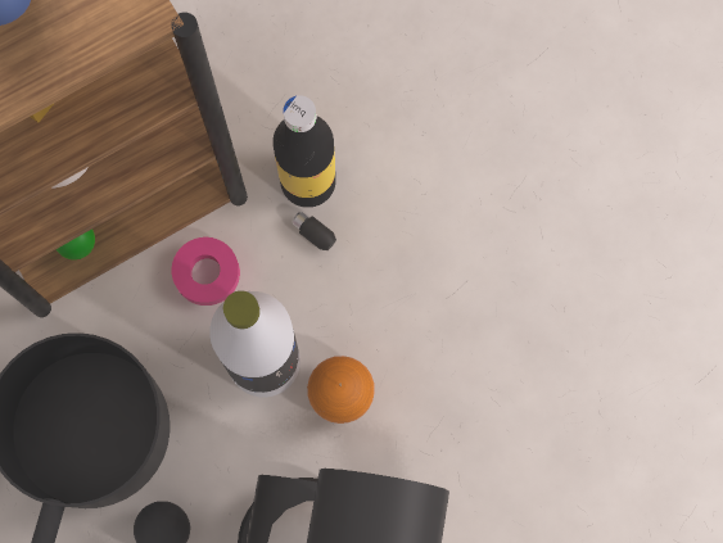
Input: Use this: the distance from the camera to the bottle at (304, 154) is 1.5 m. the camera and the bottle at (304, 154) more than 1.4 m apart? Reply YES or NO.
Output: YES
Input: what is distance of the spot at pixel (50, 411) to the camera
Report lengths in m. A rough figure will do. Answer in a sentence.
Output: It's 1.6 m away.
